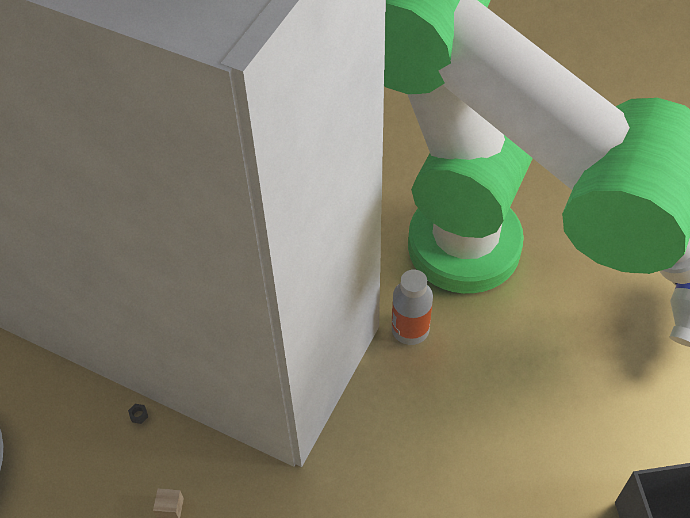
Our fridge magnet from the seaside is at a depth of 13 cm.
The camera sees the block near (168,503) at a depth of 100 cm.
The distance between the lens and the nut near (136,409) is 109 cm.
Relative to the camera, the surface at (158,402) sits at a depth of 110 cm.
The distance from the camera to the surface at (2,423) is 109 cm.
